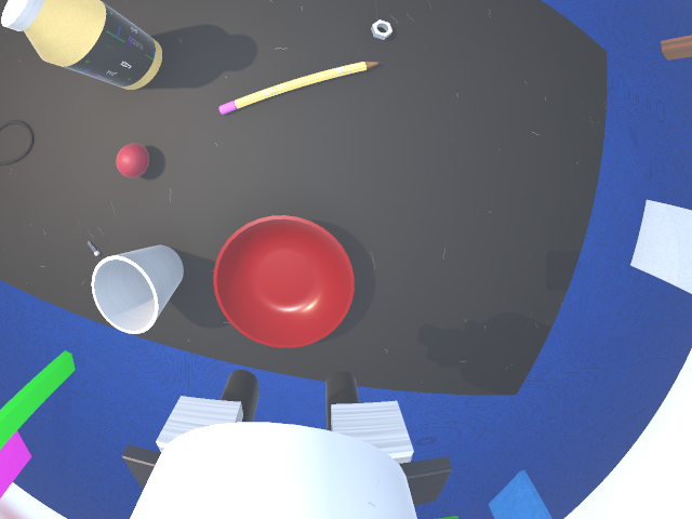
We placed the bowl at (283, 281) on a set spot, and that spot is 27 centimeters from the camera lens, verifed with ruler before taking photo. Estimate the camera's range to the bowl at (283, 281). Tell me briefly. The camera is 27 centimeters from the bowl at (283, 281).
